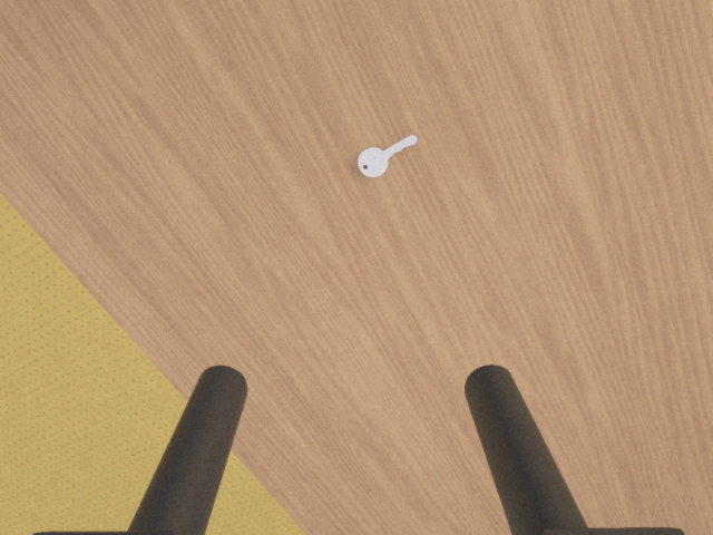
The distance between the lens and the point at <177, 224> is 16.9 inches.
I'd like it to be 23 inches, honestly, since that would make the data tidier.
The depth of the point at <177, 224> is 16.9 inches.
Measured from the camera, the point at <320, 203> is 16.2 inches away.
